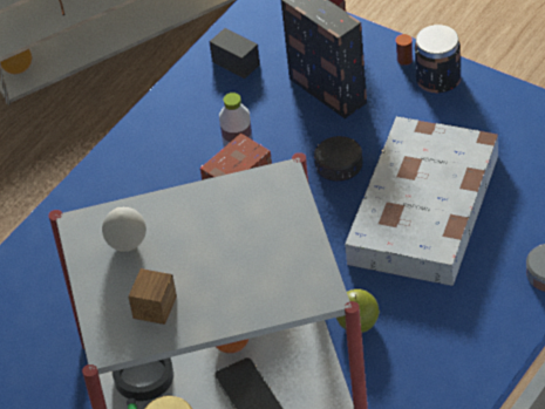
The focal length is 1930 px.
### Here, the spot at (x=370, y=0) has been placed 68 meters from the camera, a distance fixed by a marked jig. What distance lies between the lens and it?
It looks closer to 4.86 meters, so I'd double-check that 68 meters.

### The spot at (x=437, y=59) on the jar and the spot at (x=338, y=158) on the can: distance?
Close to 0.27 meters.

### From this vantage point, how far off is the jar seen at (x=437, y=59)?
3.48 meters from the camera.

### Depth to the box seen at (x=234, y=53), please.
3.58 meters or so.

